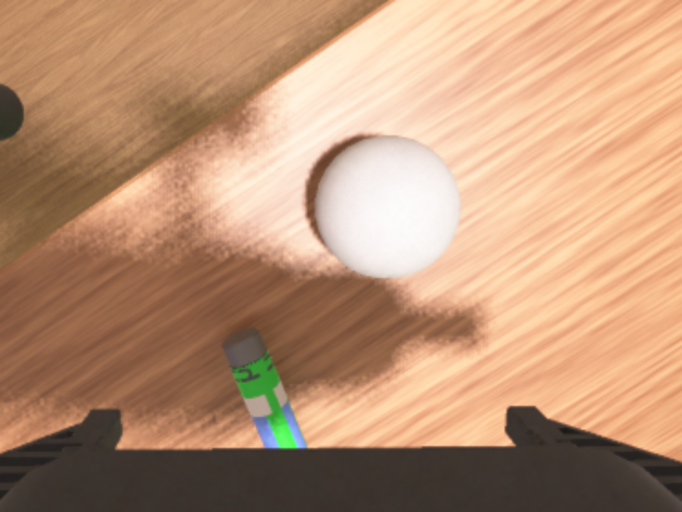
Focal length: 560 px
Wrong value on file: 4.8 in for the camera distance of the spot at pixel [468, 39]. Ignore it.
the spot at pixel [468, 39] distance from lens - 9.7 in
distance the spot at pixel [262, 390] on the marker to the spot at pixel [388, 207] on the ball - 4 in
